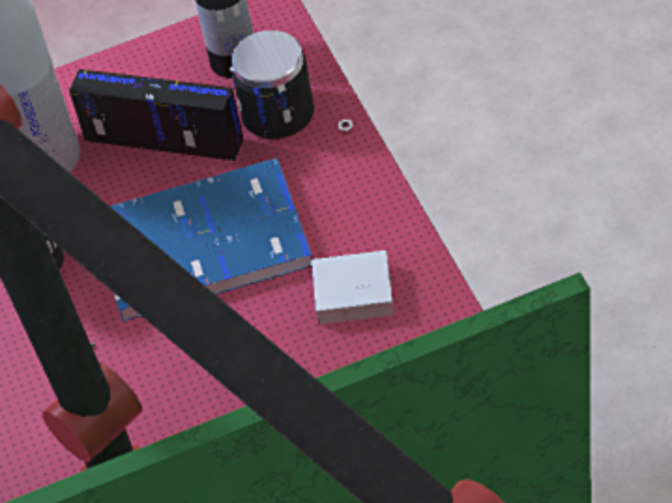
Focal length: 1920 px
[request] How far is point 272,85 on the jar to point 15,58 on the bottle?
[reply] About 0.29 m
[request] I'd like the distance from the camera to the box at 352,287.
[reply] About 2.09 m
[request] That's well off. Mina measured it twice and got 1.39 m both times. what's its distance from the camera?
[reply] 1.39 m
